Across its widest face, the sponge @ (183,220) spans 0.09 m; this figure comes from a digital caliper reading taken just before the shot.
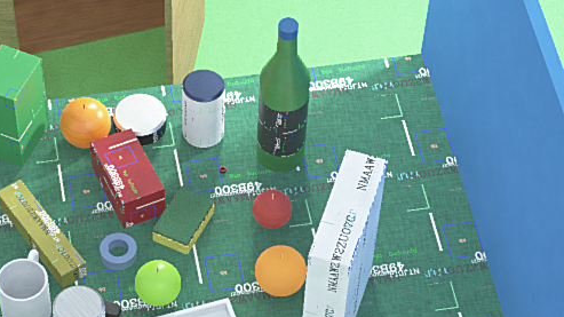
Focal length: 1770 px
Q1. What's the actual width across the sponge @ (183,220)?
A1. 0.09 m

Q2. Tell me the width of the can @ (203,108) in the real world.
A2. ~0.09 m

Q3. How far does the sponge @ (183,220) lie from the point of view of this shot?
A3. ~3.74 m

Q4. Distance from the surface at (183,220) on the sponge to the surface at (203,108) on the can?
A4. ~0.25 m

